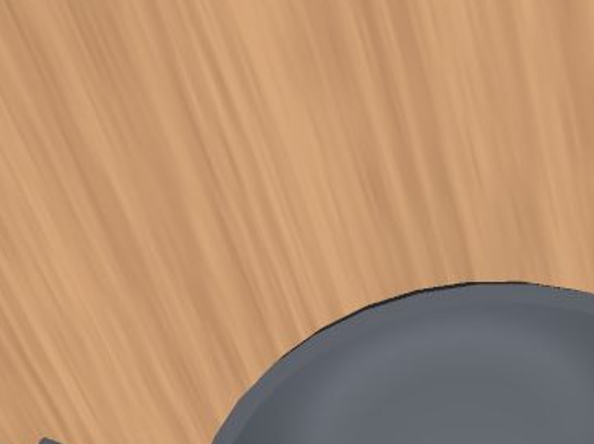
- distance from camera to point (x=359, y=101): 0.114 meters
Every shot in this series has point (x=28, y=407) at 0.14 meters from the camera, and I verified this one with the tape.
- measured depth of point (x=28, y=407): 0.14 meters
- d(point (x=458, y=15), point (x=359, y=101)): 0.02 meters
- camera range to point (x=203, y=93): 0.115 meters
